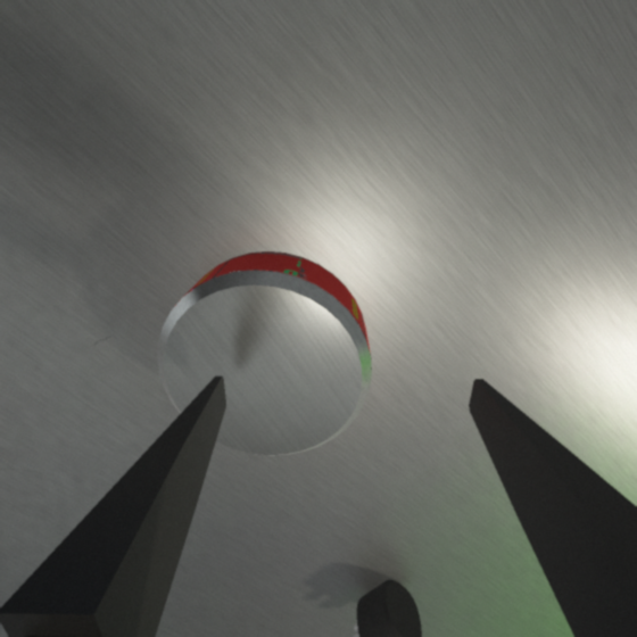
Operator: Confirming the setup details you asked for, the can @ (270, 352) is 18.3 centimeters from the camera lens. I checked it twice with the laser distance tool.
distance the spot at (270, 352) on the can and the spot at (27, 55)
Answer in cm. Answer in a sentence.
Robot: Between the spot at (270, 352) on the can and the spot at (27, 55), the distance is 17.5 centimeters.
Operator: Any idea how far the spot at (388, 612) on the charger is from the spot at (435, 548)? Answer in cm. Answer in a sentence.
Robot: Measured in 3D, the distance from the spot at (388, 612) on the charger to the spot at (435, 548) is 5.8 centimeters.
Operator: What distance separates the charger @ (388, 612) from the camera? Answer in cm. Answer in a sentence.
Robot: The charger @ (388, 612) has a depth from the camera of 28.9 centimeters.
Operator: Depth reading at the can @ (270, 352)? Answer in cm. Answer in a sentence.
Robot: The camera sees the can @ (270, 352) at a depth of 18.3 centimeters.
